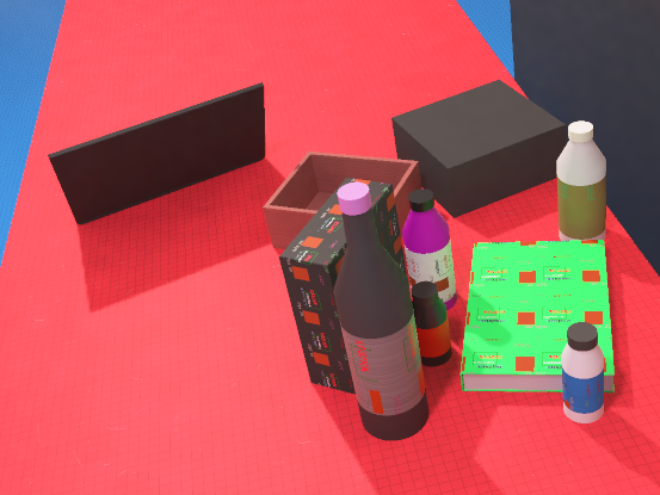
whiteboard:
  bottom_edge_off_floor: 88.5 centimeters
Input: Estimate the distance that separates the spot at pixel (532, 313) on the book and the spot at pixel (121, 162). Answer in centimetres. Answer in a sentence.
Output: In the real scene, the spot at pixel (532, 313) on the book and the spot at pixel (121, 162) are separated by 64.8 centimeters, point to point.
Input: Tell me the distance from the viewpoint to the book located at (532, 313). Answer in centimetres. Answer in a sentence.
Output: In camera coordinates, the book located at (532, 313) has a depth of 109 centimeters.
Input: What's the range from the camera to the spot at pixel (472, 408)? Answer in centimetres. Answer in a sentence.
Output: The camera is separated from the spot at pixel (472, 408) by 102.4 centimeters.
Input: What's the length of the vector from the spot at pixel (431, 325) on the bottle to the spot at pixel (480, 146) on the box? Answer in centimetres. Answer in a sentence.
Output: The direct distance between the spot at pixel (431, 325) on the bottle and the spot at pixel (480, 146) on the box works out to 35.5 centimeters.
